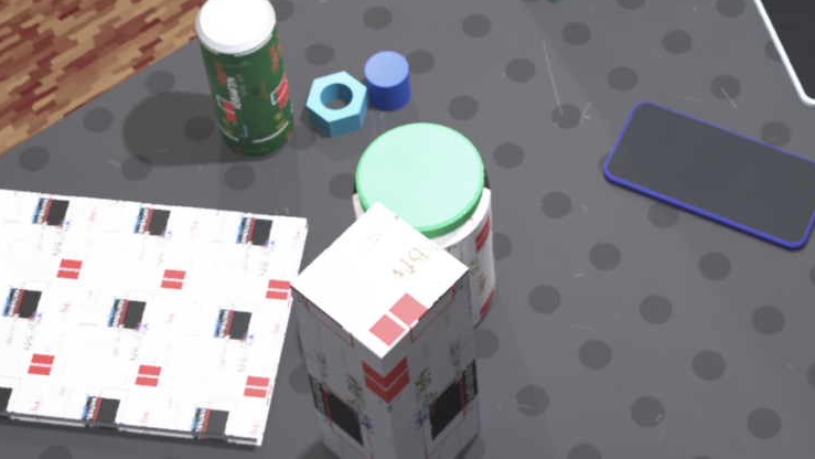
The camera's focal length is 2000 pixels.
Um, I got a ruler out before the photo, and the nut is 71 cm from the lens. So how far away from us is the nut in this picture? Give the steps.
Distance from the camera = 71.0 cm (as stated)
No estimate is needed, so the answer is 71.0 cm.
